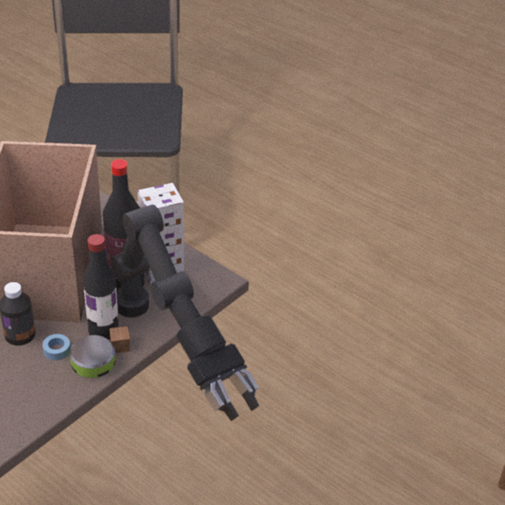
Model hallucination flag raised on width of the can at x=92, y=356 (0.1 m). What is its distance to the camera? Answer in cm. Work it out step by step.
Real span ≈ 8.3 cm
Edge pixels: (70, 356), (115, 356)
Span in the image = 115 - 70 = 45 px
Focal length ≈ 990 px
Distance = focal length * real span / span in the image = 990 * 8.3 / 45 = 182.6 cm
